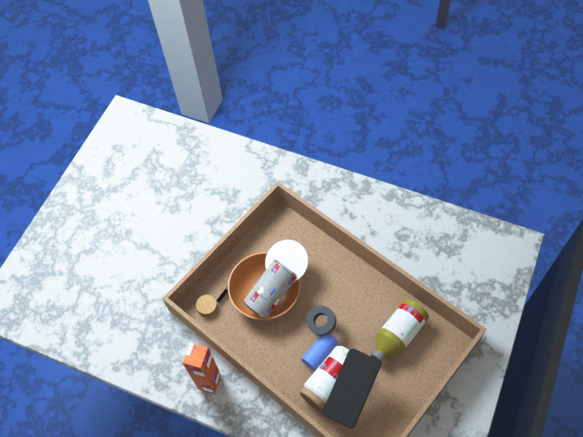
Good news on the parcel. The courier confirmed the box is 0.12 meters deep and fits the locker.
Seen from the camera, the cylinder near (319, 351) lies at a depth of 1.54 meters.
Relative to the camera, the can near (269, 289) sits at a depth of 1.54 meters.
